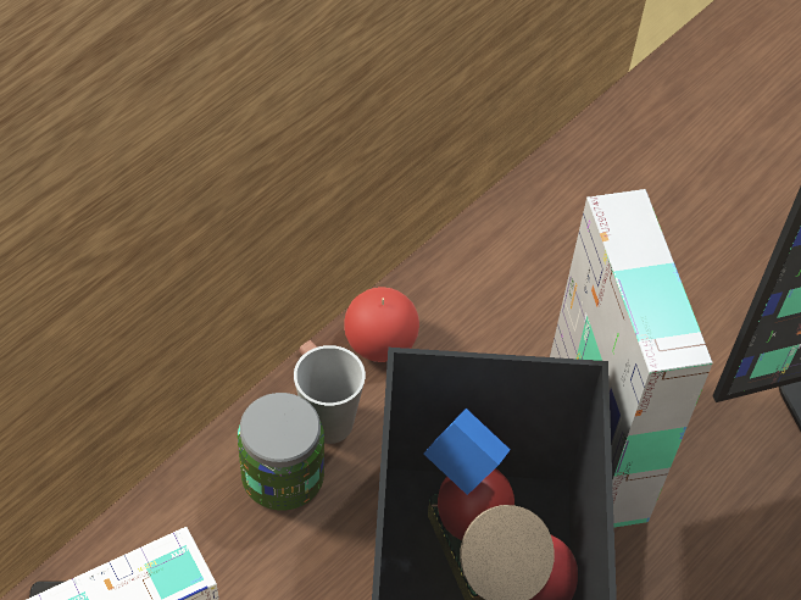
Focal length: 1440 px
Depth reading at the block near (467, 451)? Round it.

1.3 m

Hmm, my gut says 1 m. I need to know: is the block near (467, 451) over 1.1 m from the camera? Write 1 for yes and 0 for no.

1

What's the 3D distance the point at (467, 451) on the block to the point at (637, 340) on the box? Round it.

0.2 m

